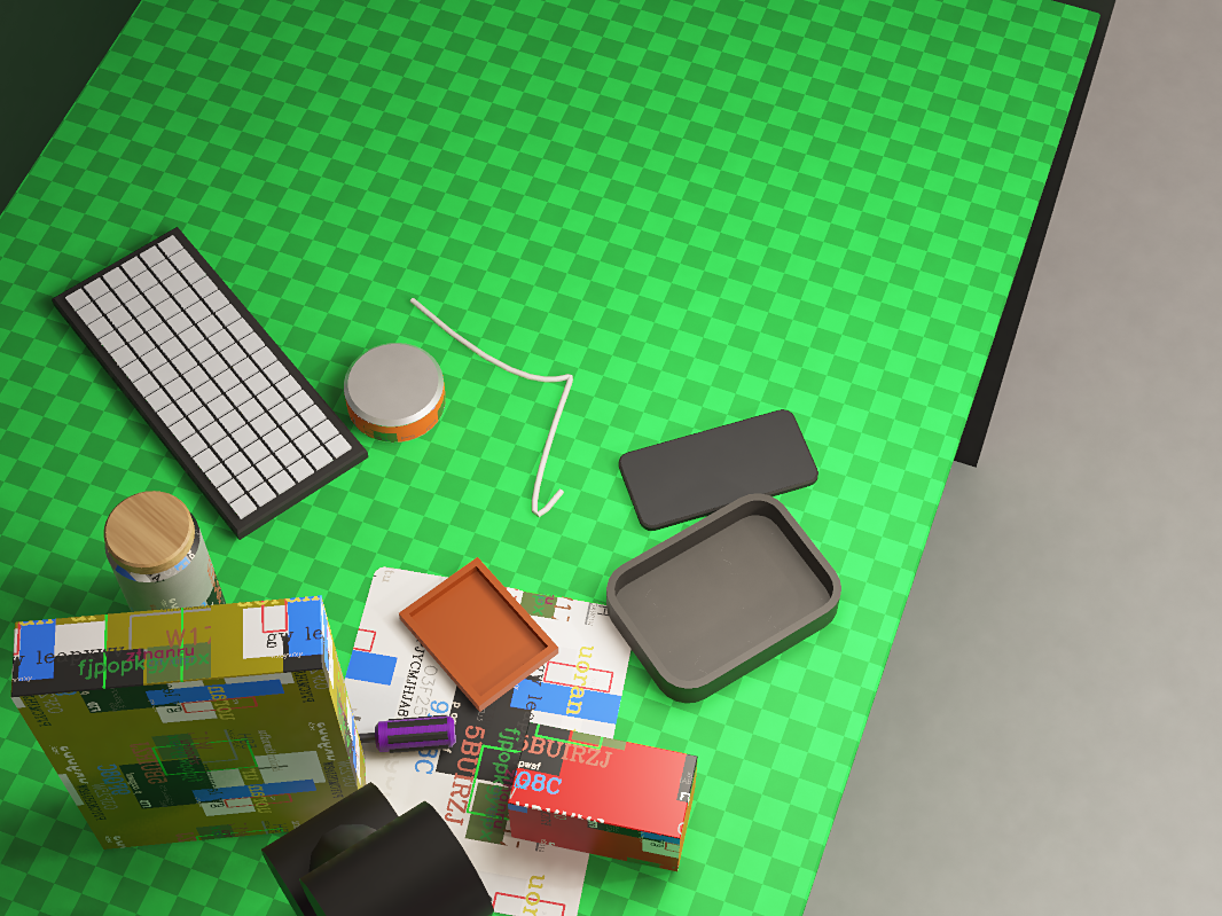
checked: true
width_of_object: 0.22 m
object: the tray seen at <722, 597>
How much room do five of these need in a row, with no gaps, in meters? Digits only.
1.1

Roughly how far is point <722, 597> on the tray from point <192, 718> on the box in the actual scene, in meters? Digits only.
0.6

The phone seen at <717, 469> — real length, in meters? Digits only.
0.2

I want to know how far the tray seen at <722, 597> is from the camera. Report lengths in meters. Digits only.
2.11

